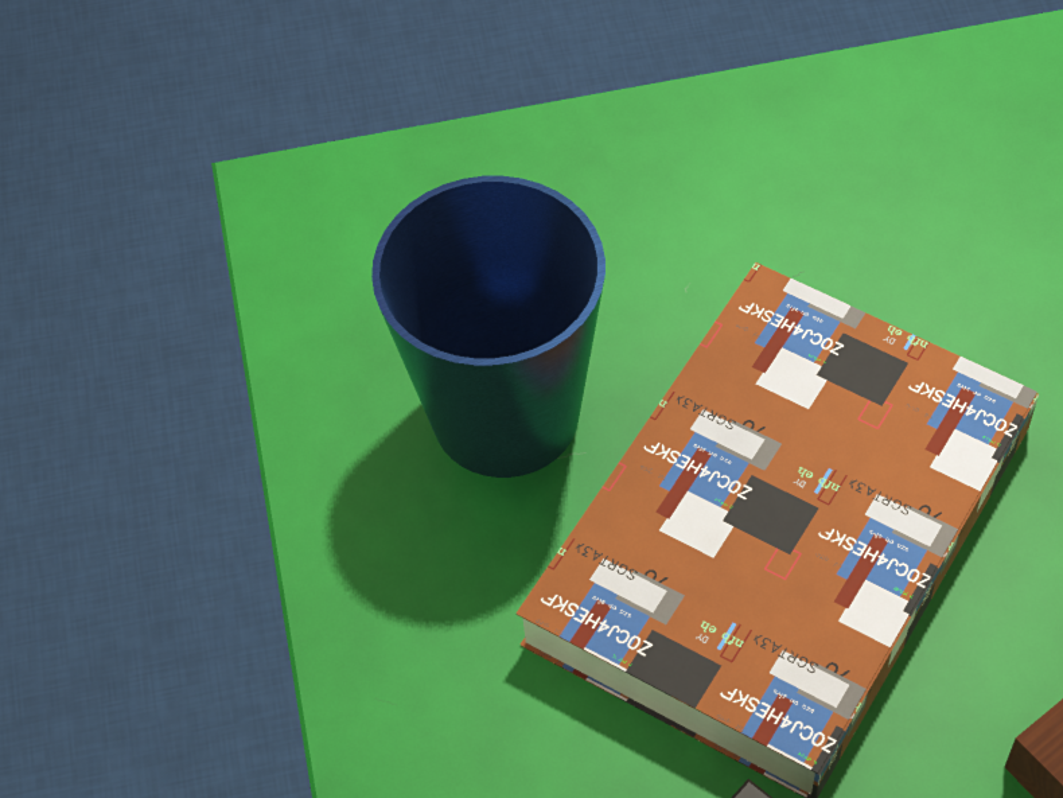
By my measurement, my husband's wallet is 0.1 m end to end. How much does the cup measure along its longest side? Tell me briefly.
Along its longest axis, the cup measures 0.122 m.
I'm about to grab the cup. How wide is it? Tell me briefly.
The cup has a width of 0.084 m.
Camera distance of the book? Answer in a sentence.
The distance from the camera to the book is 0.821 m.
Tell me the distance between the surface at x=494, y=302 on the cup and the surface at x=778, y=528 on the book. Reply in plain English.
Straight-line distance, the surface at x=494, y=302 on the cup to the surface at x=778, y=528 on the book: 0.157 m.
